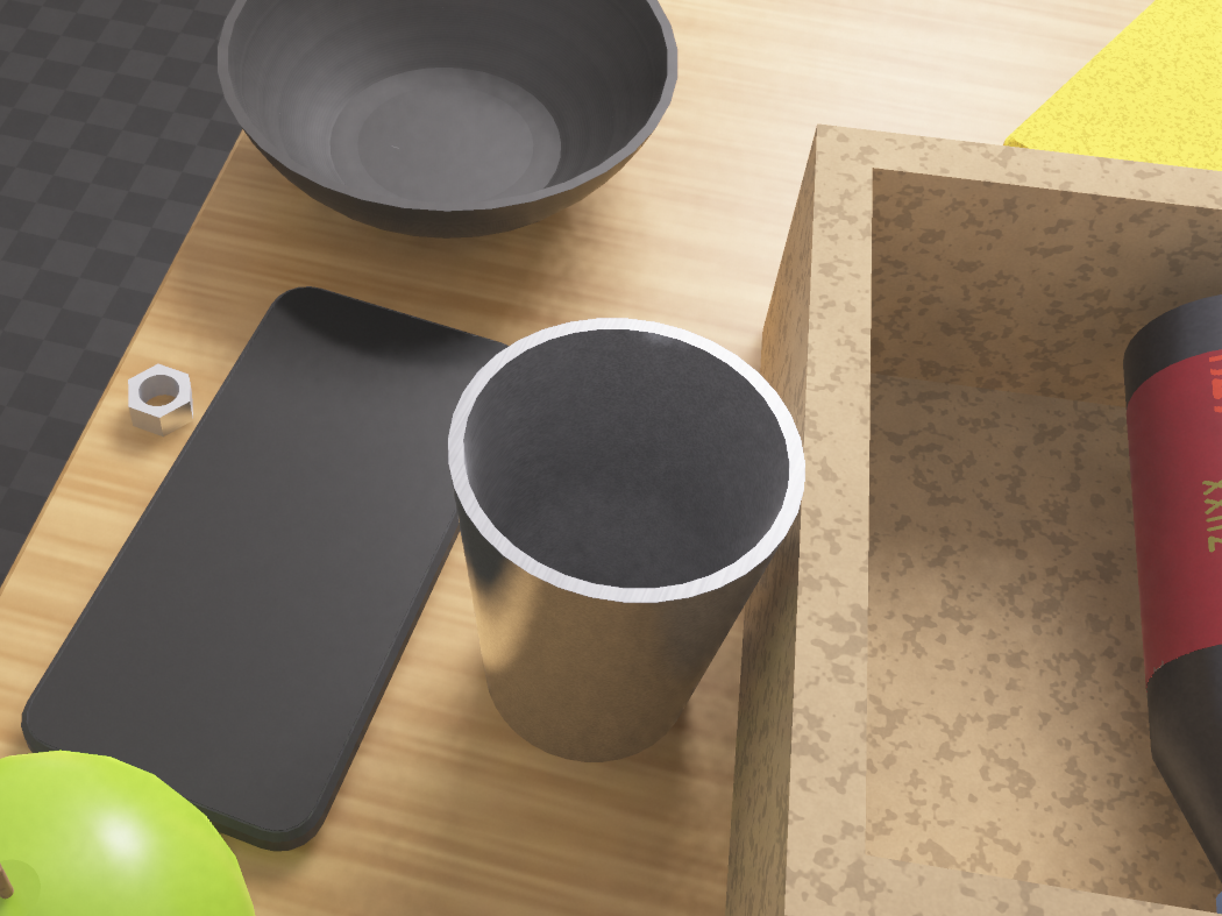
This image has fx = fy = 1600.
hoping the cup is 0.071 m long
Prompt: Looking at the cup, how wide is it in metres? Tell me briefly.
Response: Somewhere near 0.065 m.

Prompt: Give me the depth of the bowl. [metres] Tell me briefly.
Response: It's 0.497 m away.

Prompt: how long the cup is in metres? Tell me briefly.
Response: close to 0.094 m

